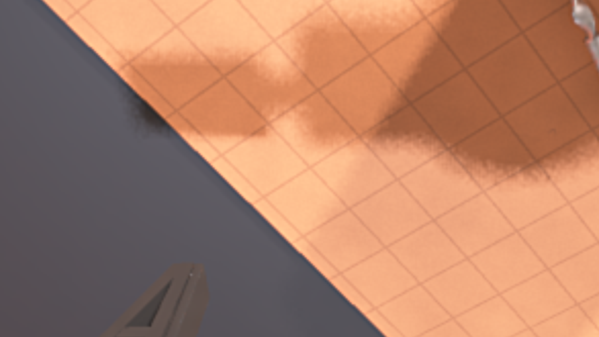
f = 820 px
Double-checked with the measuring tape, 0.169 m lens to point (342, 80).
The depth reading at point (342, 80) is 0.169 m.
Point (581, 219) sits 0.18 m from the camera.
